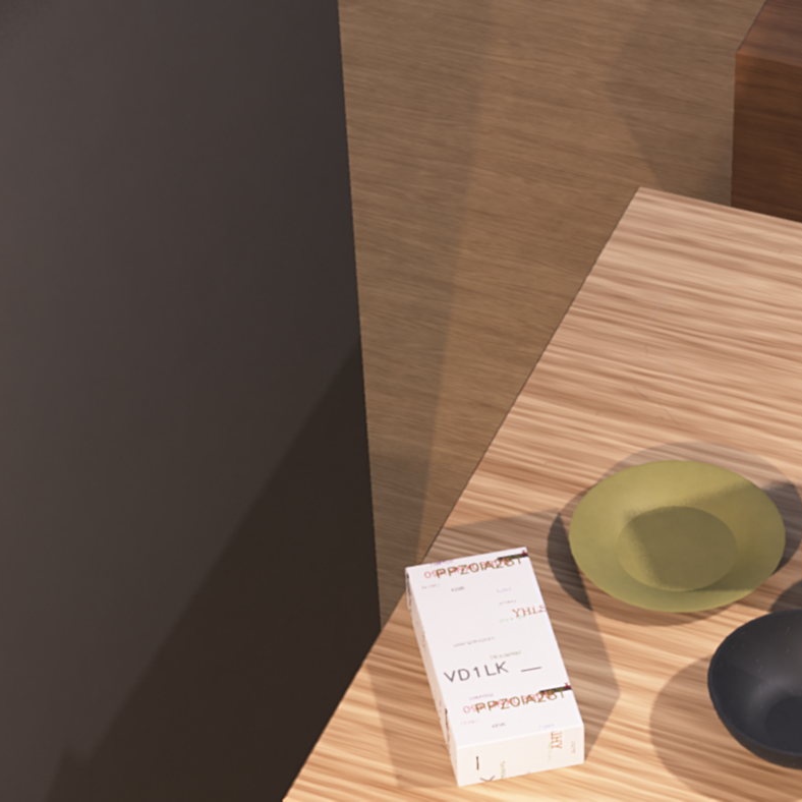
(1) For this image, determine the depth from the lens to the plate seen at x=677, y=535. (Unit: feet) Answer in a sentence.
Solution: I'd estimate 7.5 ft.
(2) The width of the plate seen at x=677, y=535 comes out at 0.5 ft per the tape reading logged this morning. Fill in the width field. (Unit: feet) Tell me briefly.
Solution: 0.5 ft
